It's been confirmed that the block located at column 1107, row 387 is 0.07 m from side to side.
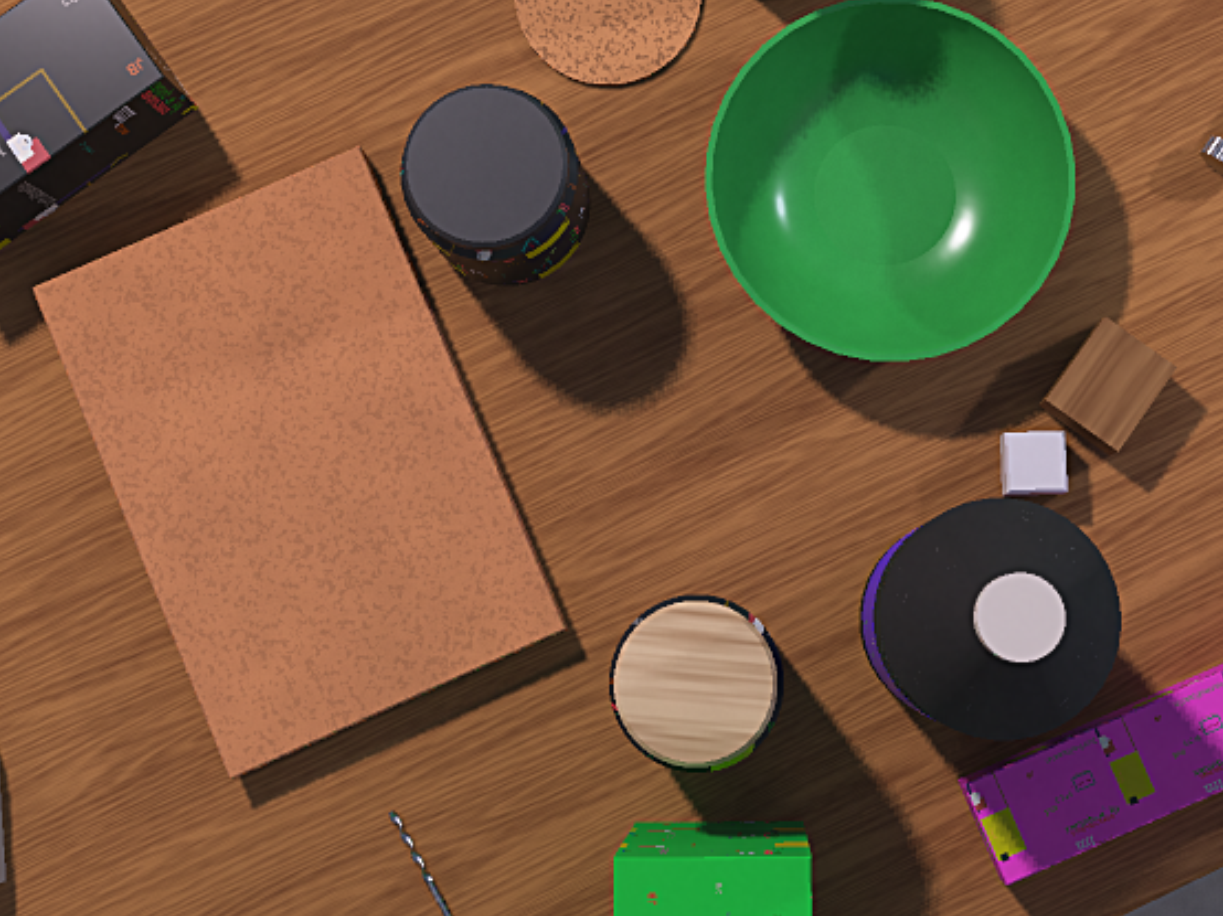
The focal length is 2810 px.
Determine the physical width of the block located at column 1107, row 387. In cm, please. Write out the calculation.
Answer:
Real size = 7.0 cm (from the question)
No estimate is needed, so the answer is 7.0 cm.
